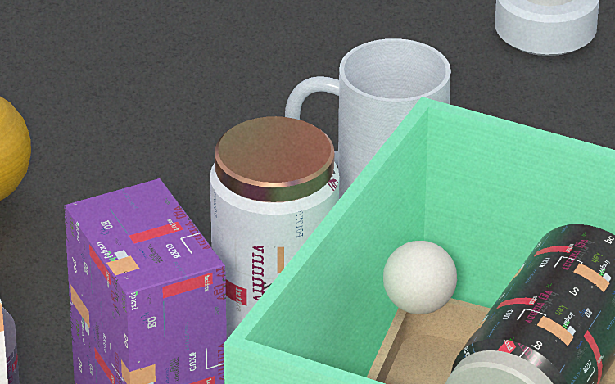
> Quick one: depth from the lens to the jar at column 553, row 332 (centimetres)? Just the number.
163
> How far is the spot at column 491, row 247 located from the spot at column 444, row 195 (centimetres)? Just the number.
4
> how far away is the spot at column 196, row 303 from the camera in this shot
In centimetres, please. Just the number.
168
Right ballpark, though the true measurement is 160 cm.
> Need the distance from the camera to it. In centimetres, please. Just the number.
160
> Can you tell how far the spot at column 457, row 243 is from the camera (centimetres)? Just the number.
175
